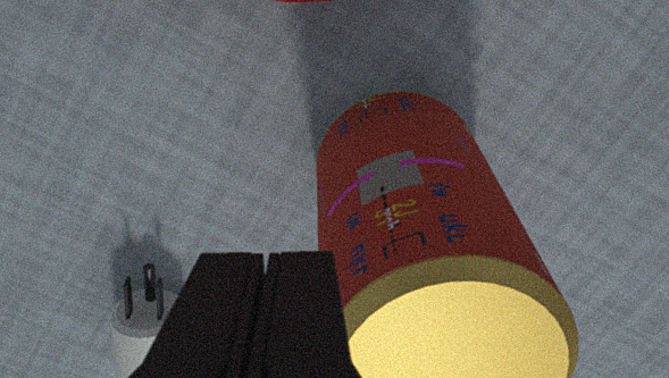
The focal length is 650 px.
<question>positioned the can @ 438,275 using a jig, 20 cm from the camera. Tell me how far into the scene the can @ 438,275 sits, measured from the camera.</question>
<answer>20 cm</answer>
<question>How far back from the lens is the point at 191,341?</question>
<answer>9 cm</answer>
